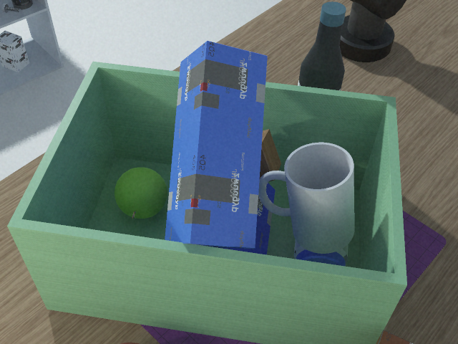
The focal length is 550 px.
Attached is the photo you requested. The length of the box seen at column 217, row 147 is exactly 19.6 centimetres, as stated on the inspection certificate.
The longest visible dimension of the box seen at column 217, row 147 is 19.6 centimetres.
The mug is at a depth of 58 centimetres.
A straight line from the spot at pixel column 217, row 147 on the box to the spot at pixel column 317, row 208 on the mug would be 13.2 centimetres long.
